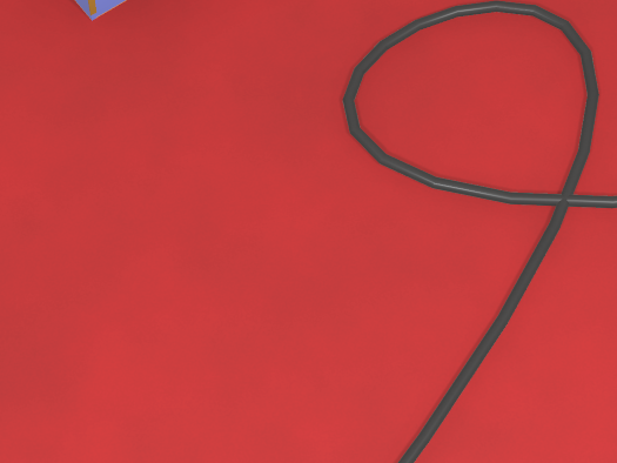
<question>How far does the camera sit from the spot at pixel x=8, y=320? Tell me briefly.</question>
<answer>About 66.5 cm from the camera.</answer>
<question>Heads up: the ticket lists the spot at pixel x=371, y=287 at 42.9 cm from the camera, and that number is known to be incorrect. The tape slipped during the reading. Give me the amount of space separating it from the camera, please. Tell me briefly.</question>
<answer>I'd estimate 67.1 cm.</answer>
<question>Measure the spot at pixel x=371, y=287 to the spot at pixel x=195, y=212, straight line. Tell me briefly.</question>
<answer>6.7 cm or so.</answer>
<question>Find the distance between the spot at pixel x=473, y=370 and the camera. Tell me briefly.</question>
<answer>The camera is 65.2 cm from the spot at pixel x=473, y=370.</answer>
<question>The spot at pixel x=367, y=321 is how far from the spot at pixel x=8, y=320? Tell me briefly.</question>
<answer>That's roughly 11.9 cm.</answer>
